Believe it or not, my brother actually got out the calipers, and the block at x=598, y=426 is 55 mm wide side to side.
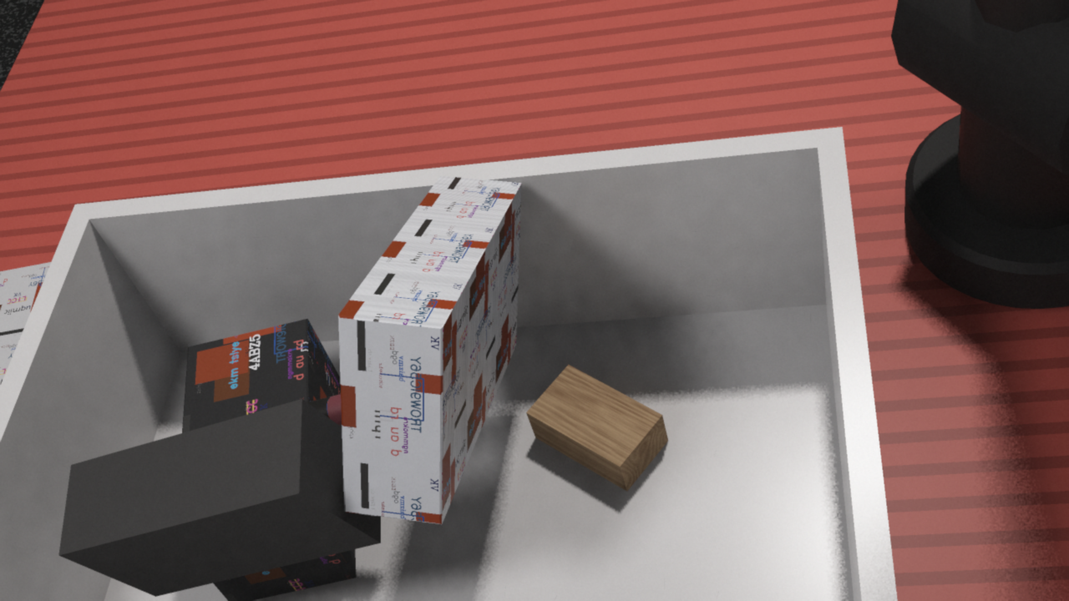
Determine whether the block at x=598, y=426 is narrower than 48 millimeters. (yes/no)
No.
